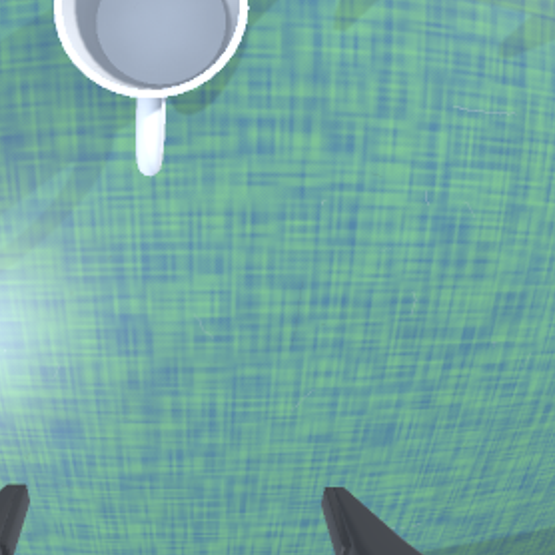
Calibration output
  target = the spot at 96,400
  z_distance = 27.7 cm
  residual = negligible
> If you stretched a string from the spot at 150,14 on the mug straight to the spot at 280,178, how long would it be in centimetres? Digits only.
9.4
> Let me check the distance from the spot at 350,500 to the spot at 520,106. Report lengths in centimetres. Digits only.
22.2
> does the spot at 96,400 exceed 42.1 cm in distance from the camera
no
